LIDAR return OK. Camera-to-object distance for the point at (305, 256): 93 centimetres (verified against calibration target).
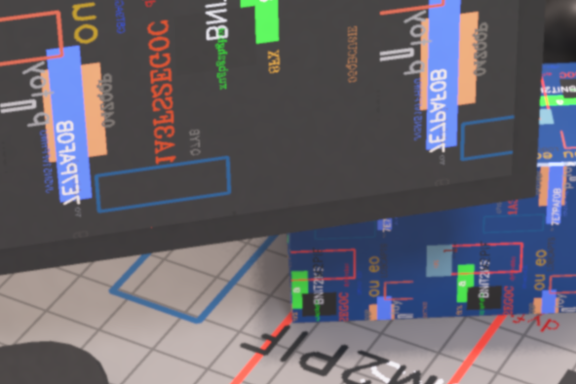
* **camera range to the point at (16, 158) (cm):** 77
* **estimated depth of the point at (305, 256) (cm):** 93
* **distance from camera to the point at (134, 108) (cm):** 77
